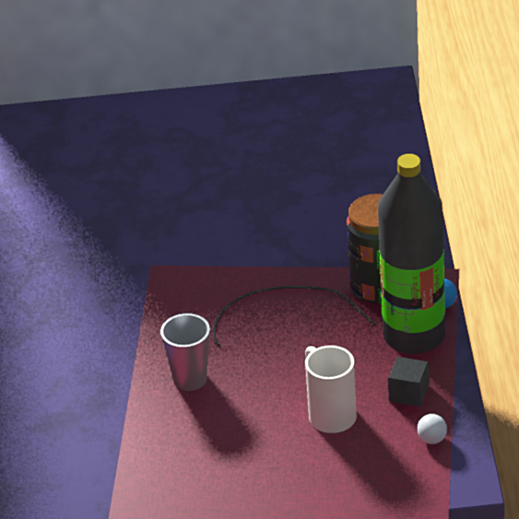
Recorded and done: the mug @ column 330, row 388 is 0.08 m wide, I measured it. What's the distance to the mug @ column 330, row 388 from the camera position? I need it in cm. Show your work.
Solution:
True size: about 8.0 cm (given)
Edges: (307, 390), (354, 387)
Size in pixels = sqrt((354 - 307)^2 + (390 - 387)^2) = 47 px
Focal length: about 2930 px
Distance = focal length * true size / size in pixels = 2930 * 8.0 / 47 = 498.7 cm
